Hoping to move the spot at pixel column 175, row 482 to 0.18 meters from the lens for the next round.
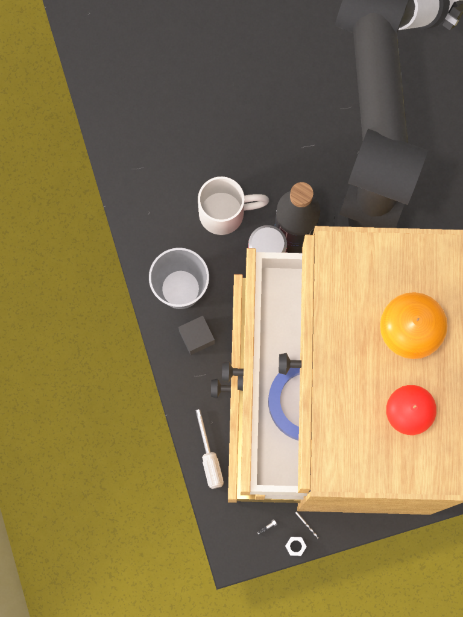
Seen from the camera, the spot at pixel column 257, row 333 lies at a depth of 1.99 meters.
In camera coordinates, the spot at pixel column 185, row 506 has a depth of 2.9 meters.
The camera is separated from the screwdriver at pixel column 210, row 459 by 2.18 meters.
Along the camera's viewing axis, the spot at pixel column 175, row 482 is 2.91 meters out.
